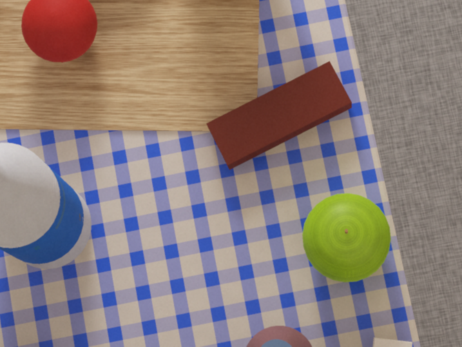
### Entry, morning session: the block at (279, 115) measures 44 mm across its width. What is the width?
44 mm.

